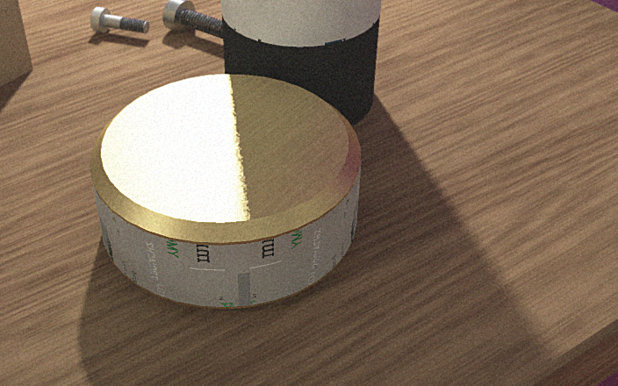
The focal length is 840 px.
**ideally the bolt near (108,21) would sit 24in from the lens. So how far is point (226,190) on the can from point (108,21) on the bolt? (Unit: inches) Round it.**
7in

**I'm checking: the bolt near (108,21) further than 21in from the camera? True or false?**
False

